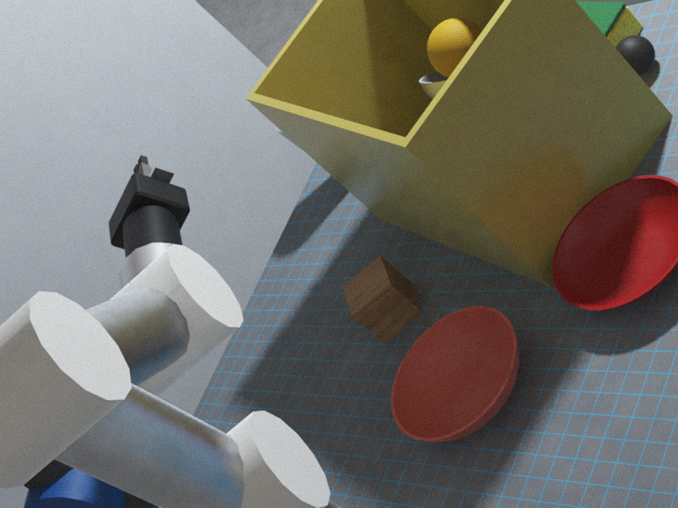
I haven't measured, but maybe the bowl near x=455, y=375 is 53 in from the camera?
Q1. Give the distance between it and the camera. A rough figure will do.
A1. Approximately 49 in

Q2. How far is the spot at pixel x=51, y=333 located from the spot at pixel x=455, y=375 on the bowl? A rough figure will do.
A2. Approximately 19 in

